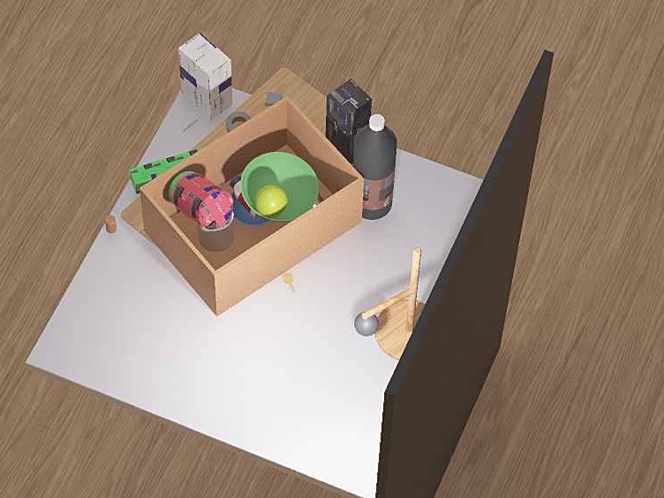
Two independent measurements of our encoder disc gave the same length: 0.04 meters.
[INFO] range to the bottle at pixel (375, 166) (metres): 4.3
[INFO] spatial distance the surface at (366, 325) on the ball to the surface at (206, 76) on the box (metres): 0.7
